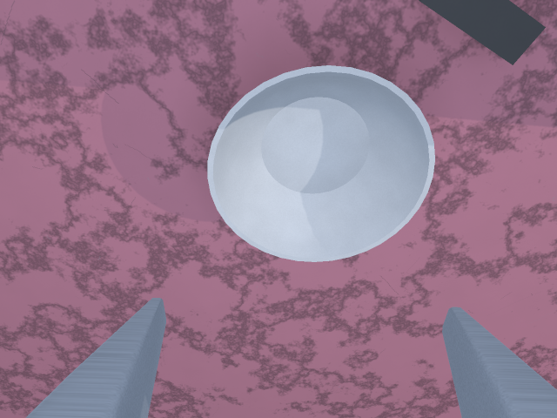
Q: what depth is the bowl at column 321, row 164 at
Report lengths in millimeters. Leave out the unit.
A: 285
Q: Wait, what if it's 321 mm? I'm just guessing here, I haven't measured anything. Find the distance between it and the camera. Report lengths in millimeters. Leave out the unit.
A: 285
